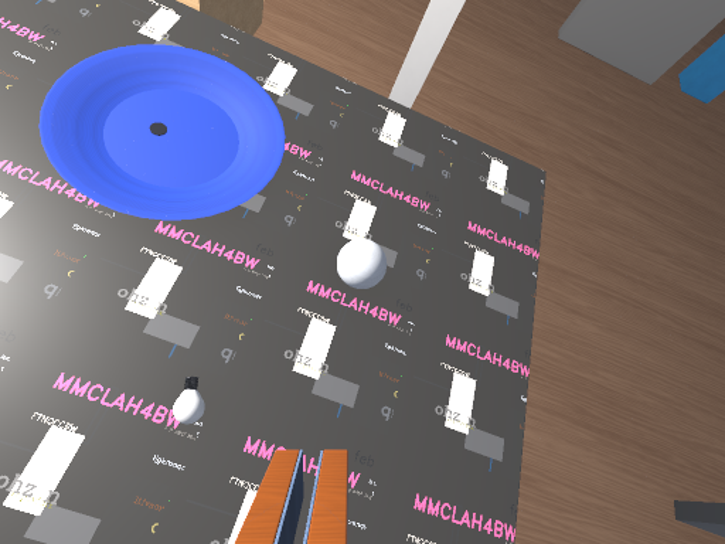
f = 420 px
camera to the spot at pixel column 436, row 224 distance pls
0.57 m
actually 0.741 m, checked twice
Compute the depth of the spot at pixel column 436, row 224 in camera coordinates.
0.741 m
